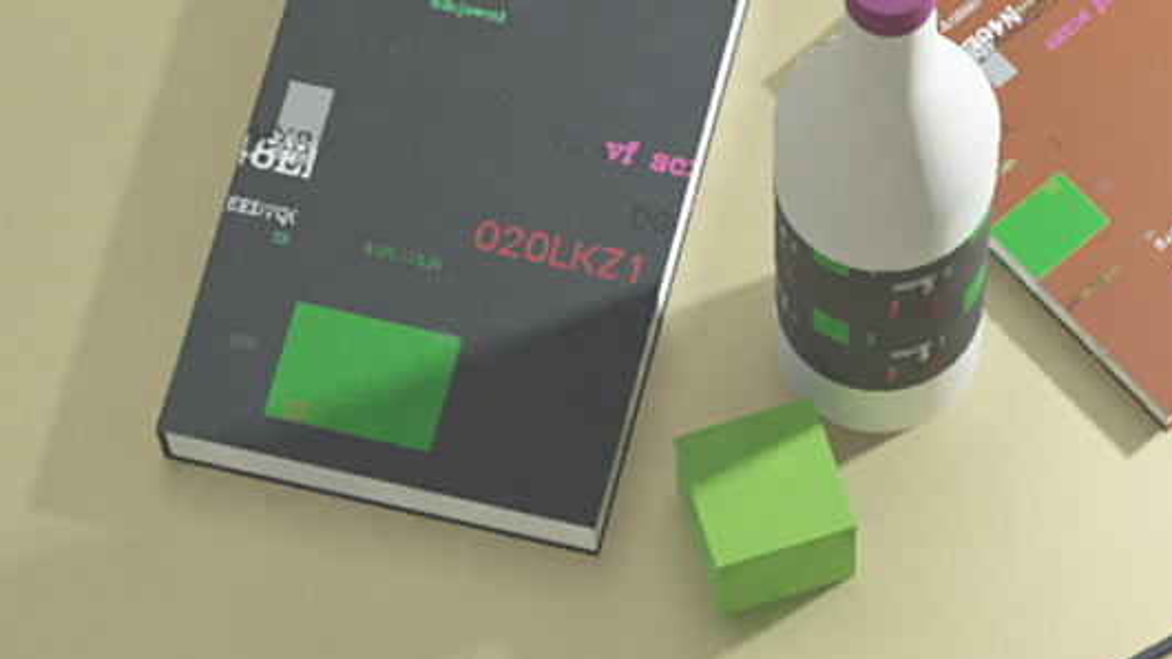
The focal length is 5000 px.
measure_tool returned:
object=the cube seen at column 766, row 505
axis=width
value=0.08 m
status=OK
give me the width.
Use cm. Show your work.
True span = 8.0 cm (your figure)
No estimate is needed, so the answer is 8.0 cm.
